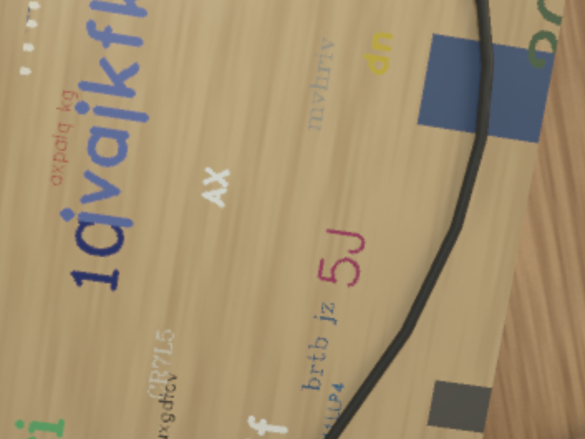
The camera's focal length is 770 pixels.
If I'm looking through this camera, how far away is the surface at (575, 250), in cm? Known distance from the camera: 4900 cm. I think there's been a mix-up: it looks like 22.6 cm, not 4900 cm.
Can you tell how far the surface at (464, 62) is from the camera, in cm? 21.1 cm
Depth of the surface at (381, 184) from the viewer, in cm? 21.2 cm
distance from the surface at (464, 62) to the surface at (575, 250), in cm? 6.2 cm
